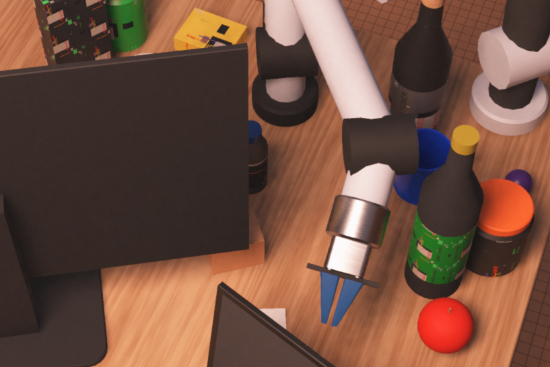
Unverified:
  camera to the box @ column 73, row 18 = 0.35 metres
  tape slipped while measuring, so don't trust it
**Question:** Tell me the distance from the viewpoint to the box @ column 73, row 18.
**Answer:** Roughly 1.63 metres

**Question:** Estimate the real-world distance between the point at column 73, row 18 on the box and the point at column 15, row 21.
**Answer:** Roughly 0.23 metres

